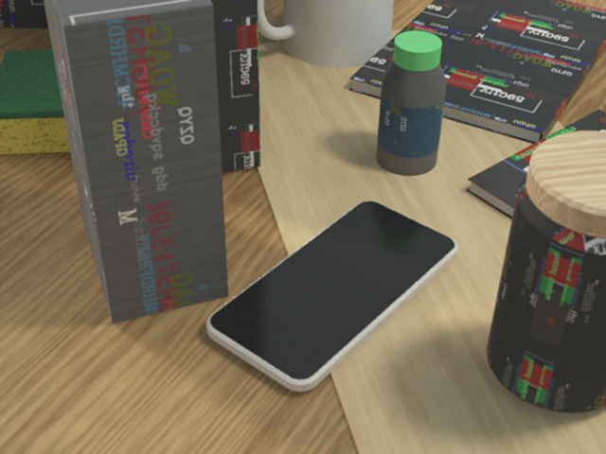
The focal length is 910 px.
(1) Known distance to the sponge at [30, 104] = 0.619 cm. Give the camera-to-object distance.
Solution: Roughly 0.619 m. The 0.619 cm figure must have the wrong number or unit.
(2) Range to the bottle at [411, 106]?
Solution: Roughly 0.583 m.
